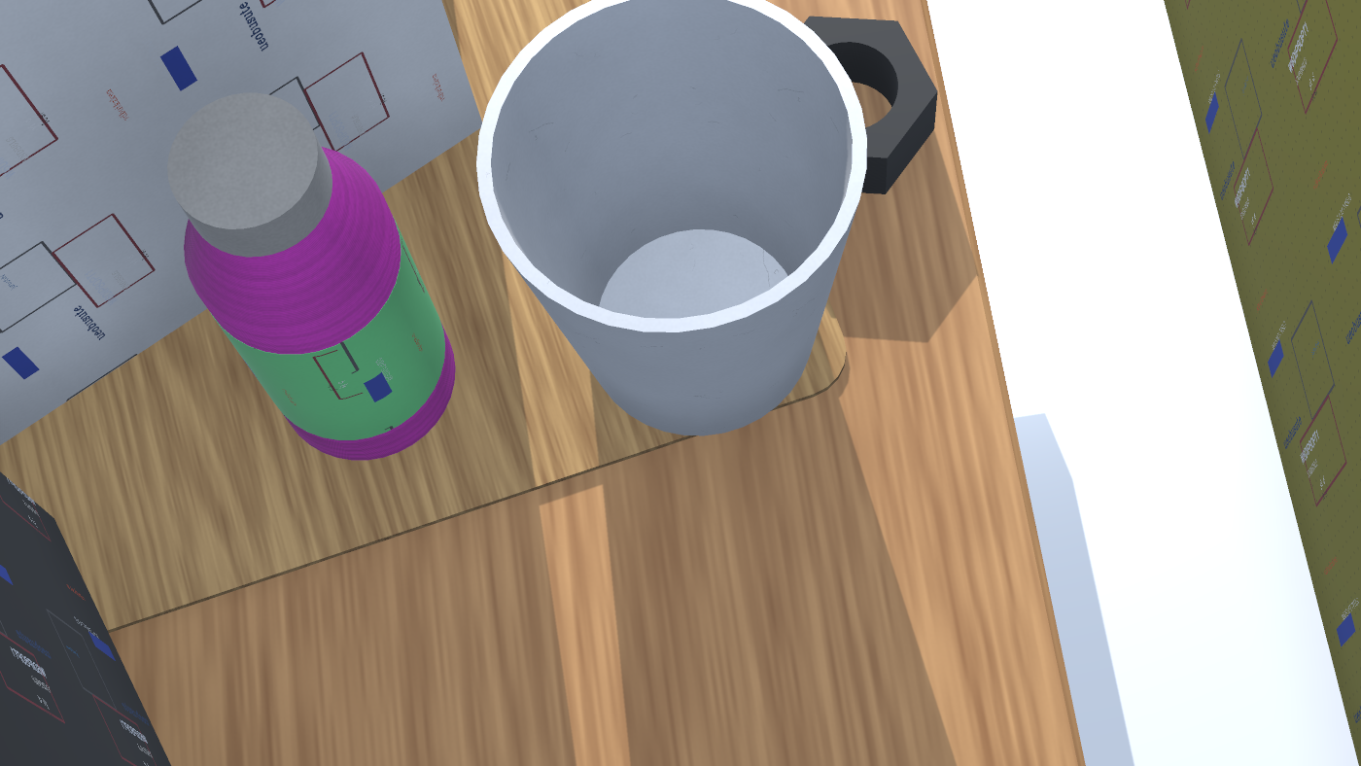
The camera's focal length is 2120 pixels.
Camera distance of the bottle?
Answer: The depth of the bottle is 43.2 cm.
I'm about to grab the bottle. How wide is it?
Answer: Edge to edge, the bottle spans 4.2 cm.
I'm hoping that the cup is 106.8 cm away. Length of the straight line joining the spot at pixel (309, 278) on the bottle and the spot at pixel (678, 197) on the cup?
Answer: Taking depth into account, the spot at pixel (309, 278) on the bottle and the spot at pixel (678, 197) on the cup are 11.5 cm apart.
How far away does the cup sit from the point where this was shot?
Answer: The cup sits 51.6 cm from the camera.
